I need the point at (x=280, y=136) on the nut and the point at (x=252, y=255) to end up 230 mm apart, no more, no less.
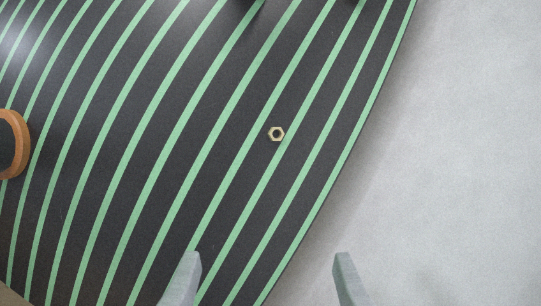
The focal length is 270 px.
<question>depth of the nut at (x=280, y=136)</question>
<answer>310 mm</answer>
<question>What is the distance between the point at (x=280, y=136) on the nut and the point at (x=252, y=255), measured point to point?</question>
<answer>153 mm</answer>
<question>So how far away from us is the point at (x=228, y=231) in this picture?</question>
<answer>310 mm</answer>
